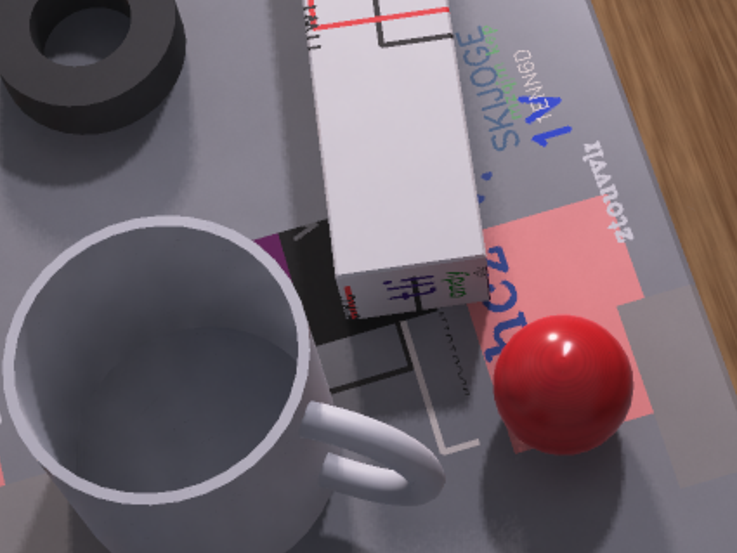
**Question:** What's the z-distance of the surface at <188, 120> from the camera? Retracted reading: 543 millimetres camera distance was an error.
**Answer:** about 655 millimetres

